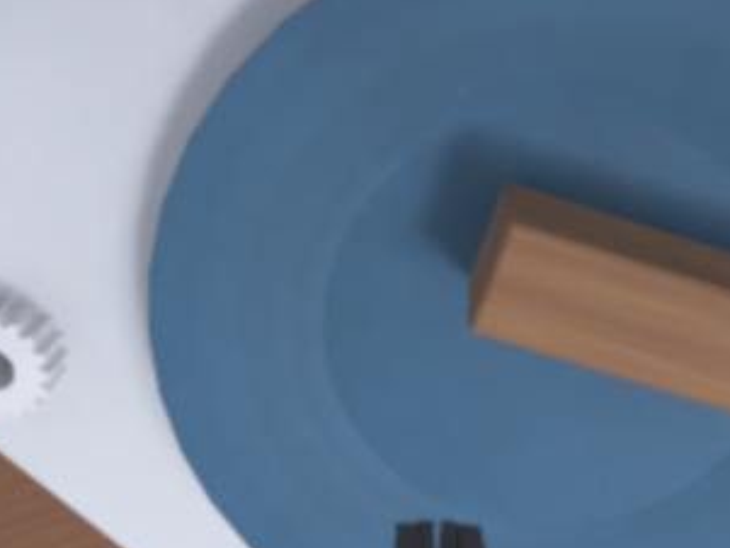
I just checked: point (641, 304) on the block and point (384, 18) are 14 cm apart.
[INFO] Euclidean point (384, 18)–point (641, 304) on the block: 14 cm
